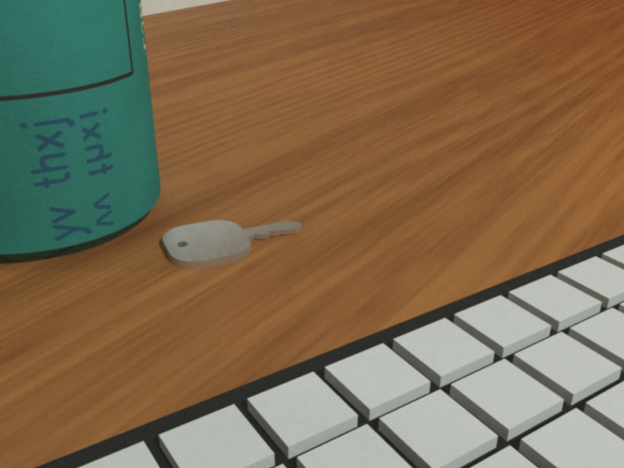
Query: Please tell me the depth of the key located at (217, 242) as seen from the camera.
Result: Estimated at 22.9 centimetres.
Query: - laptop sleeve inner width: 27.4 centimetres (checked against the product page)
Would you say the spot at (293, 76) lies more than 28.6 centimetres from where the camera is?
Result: Yep.
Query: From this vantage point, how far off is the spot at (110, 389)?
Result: Maybe 16.7 centimetres.
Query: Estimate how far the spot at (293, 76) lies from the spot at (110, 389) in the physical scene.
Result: It comes to 30.5 centimetres.
